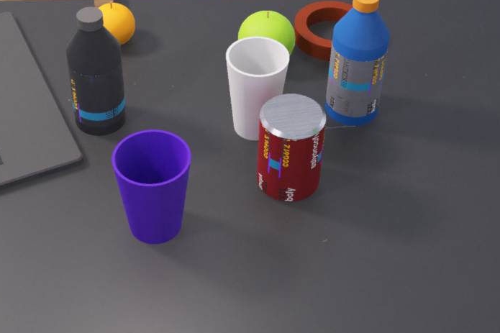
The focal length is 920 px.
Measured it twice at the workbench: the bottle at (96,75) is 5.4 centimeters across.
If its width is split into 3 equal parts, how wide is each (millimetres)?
18

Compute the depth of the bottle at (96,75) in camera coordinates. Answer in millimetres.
952

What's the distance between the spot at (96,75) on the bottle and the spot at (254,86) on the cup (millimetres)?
164

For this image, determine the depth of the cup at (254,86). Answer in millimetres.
947

